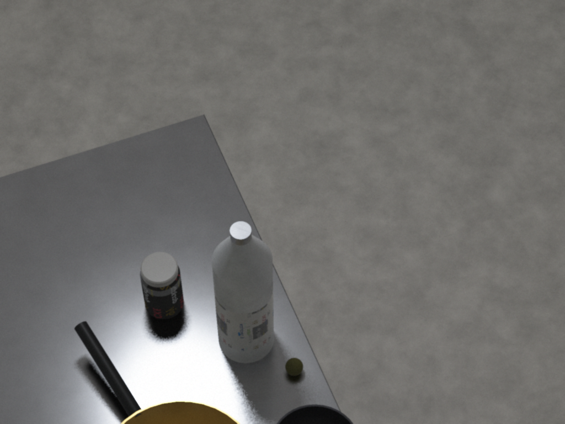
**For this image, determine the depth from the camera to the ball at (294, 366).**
It's roughly 6.8 ft from the lens.

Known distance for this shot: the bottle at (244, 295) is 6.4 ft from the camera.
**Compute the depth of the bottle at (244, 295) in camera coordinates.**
You said it's 6.4 ft.

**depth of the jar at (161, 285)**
The depth is 6.8 ft.

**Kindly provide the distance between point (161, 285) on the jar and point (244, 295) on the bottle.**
Straight line: 0.6 ft.

